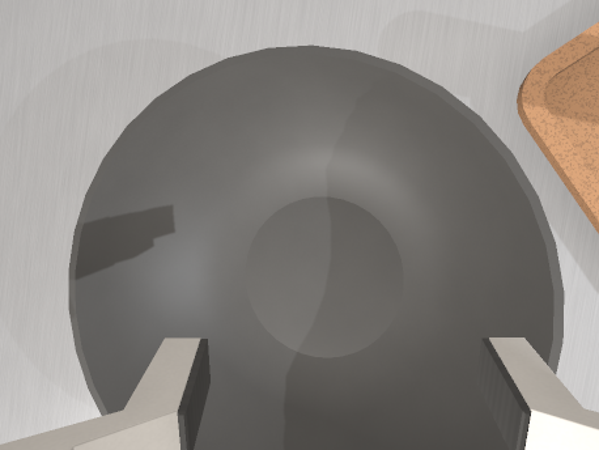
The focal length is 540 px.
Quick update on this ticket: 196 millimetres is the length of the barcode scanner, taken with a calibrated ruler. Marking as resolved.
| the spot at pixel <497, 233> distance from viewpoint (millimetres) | 197 |
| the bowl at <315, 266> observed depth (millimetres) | 245 |
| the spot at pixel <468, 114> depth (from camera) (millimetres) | 172 |
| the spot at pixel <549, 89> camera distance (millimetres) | 218 |
